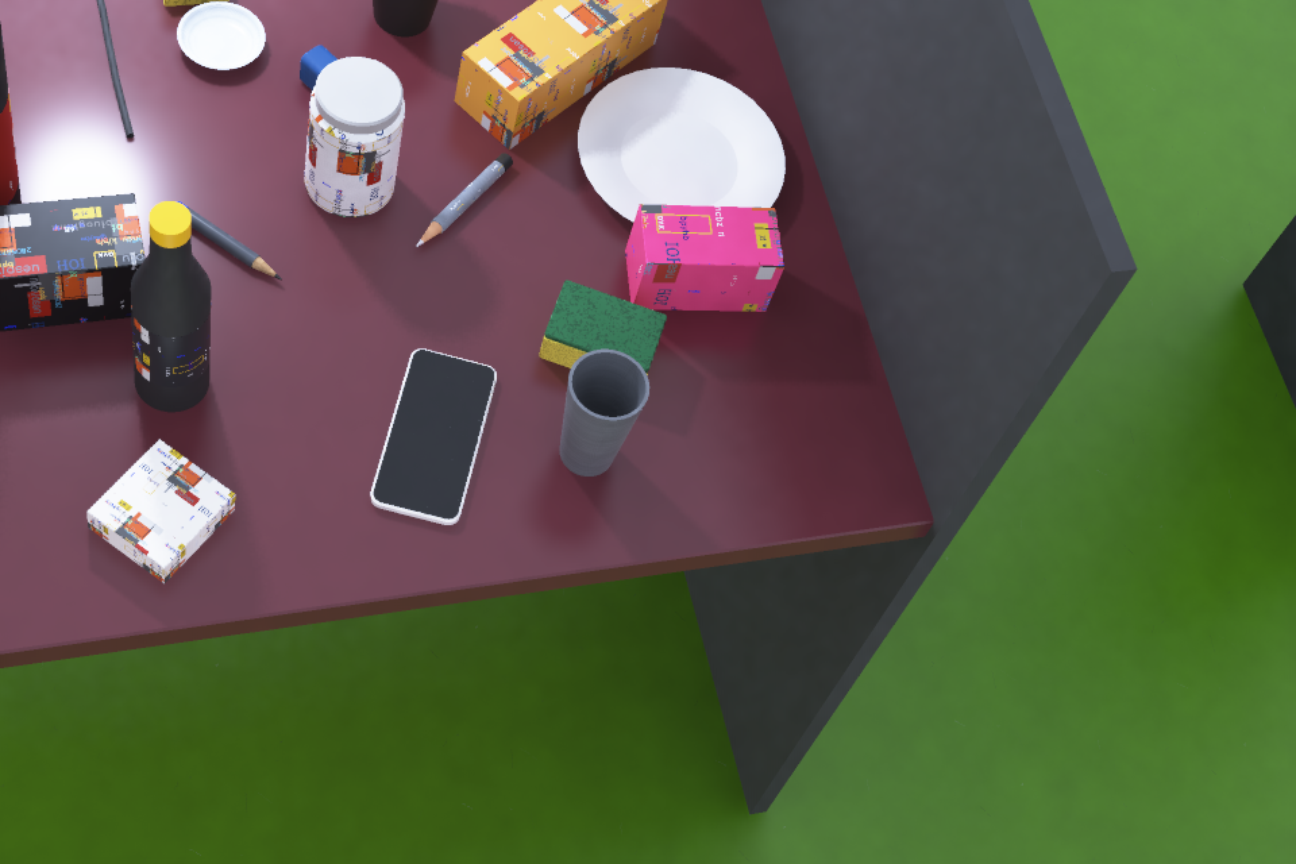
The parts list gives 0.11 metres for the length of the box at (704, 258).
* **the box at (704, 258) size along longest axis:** 0.11 metres
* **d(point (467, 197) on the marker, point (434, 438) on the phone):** 0.2 metres
